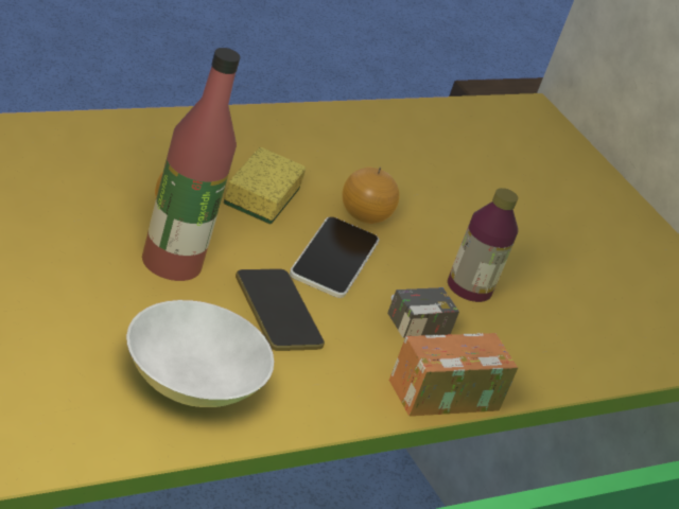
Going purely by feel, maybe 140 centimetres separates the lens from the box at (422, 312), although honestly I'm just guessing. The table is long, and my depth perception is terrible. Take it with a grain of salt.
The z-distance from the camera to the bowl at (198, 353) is 188 centimetres.
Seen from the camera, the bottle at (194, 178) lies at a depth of 190 centimetres.
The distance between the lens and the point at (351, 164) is 232 centimetres.
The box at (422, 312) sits 201 centimetres from the camera.
